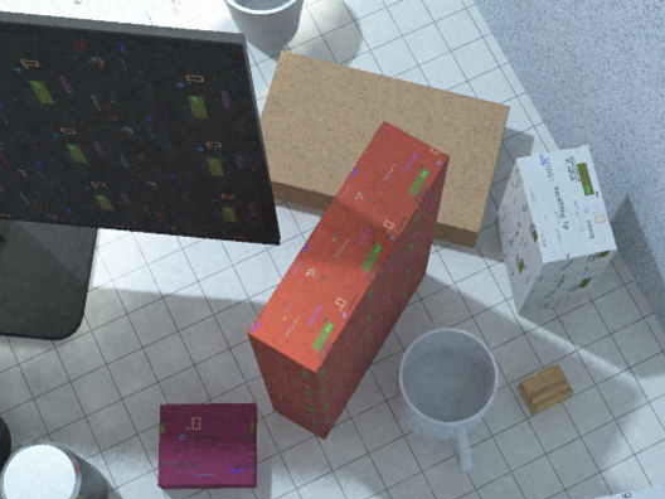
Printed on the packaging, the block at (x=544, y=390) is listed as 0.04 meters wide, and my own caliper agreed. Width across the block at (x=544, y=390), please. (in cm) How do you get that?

True size ≈ 4.0 cm (given)
So the width is 4.0 cm.
